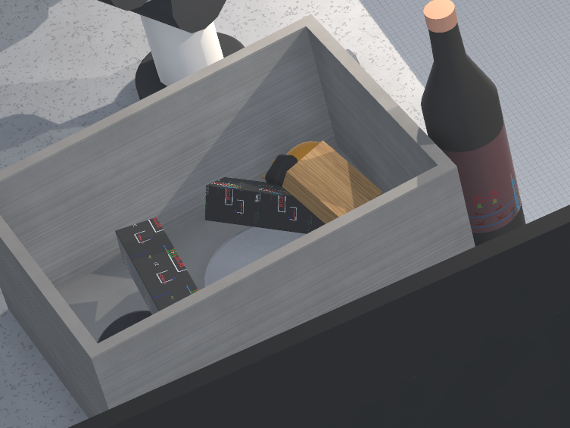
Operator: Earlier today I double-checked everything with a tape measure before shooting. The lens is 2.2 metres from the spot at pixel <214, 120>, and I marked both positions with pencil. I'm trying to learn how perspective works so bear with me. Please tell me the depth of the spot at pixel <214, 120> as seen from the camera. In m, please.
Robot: 2.2 metres
